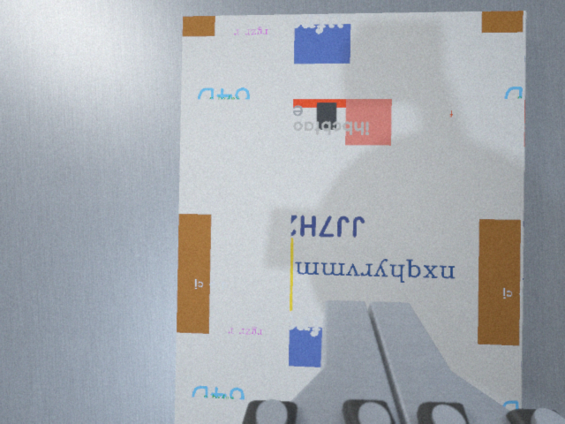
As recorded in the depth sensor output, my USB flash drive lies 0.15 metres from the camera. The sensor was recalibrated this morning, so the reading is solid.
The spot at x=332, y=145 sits 0.13 metres from the camera.
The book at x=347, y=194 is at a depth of 0.13 metres.
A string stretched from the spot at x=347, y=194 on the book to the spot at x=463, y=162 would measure 0.05 metres.
